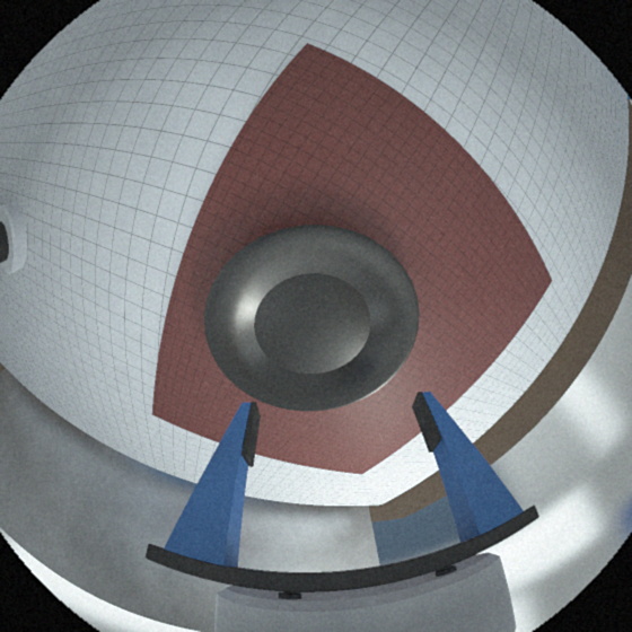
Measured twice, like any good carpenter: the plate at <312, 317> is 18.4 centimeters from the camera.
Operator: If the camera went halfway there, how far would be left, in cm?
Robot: 9.2 centimeters
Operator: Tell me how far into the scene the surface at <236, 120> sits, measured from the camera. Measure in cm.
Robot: ~11.5 centimeters
